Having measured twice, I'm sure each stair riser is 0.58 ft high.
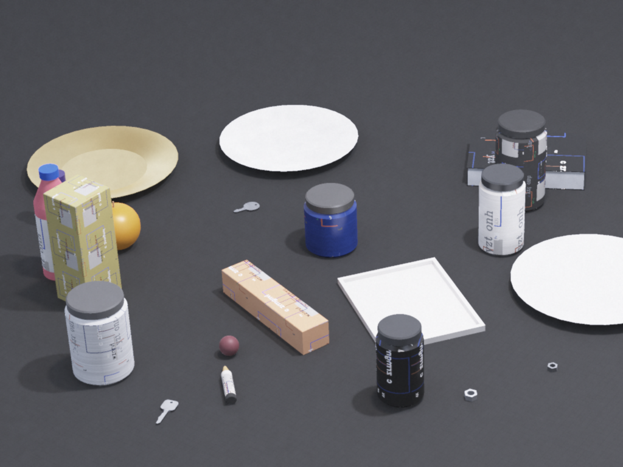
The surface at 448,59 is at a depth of 10.7 ft.
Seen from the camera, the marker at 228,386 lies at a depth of 7.7 ft.
